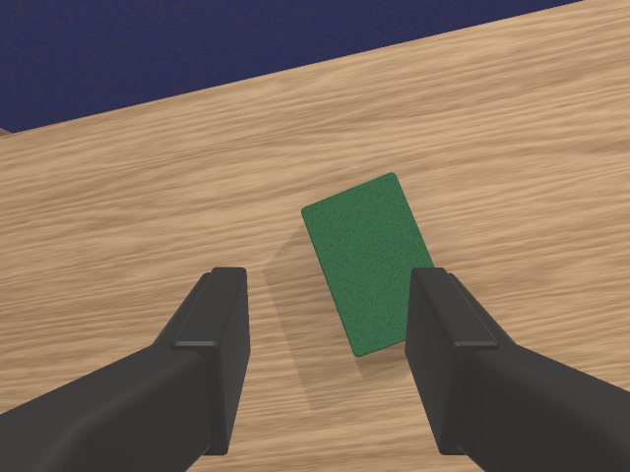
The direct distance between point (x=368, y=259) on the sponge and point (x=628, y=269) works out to 18.2 centimetres.
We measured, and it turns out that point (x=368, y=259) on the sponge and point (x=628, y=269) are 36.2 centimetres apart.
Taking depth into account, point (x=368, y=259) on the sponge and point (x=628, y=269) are 36.2 centimetres apart.
